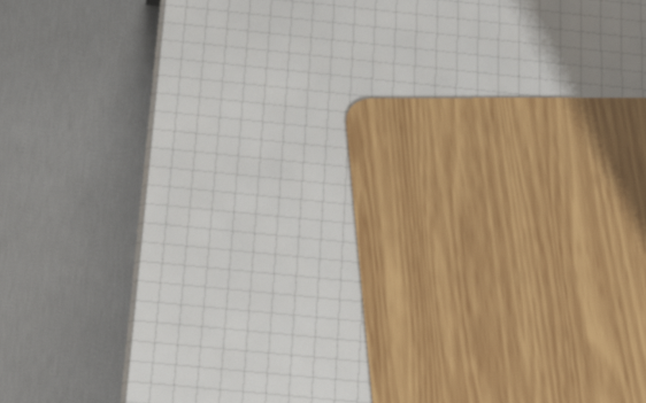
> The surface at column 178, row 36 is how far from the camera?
1132 mm
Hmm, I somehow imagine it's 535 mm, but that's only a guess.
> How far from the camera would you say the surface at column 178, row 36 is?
1132 mm
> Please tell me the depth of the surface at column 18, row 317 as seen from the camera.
2102 mm
